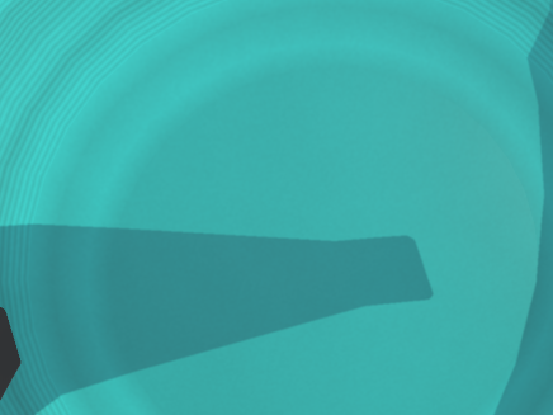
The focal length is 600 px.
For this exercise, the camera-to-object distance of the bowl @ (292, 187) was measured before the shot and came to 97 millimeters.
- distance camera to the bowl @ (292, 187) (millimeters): 97
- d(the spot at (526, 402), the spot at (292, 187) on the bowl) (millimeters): 60
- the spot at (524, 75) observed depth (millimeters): 95
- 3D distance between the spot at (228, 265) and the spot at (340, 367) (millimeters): 27
